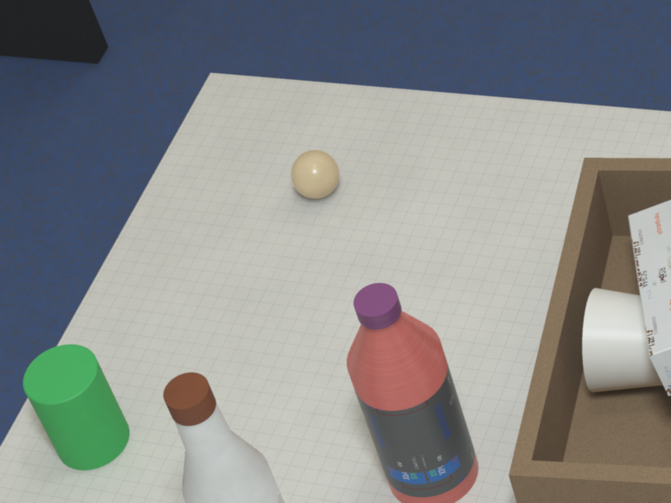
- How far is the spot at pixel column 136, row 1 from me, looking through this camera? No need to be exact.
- roughly 3.2m
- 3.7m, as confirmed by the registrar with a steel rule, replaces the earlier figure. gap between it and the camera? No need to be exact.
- 3.7m
